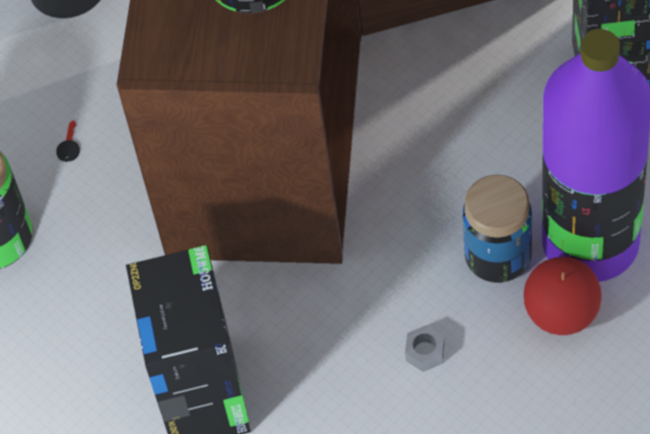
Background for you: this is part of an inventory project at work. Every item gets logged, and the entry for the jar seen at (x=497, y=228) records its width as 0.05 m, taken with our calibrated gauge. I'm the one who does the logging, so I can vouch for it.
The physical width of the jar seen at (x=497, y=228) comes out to 0.05 m.
